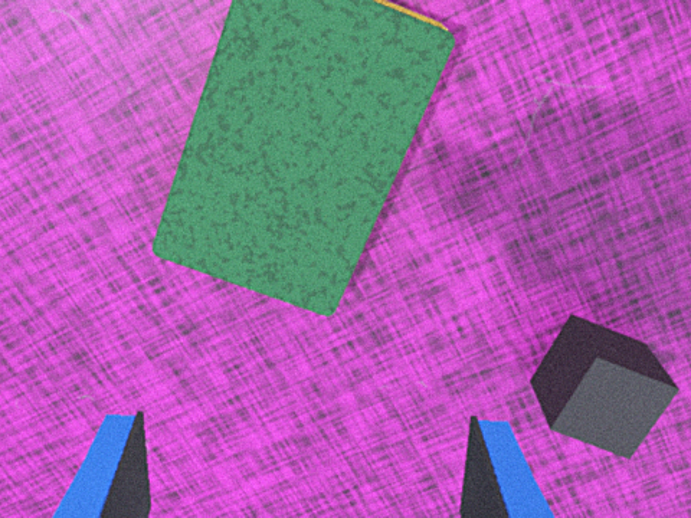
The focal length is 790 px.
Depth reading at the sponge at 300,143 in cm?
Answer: 26 cm
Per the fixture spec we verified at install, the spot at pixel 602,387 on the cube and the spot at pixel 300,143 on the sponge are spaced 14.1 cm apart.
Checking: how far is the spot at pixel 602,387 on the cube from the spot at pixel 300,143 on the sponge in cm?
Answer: 14.1 cm
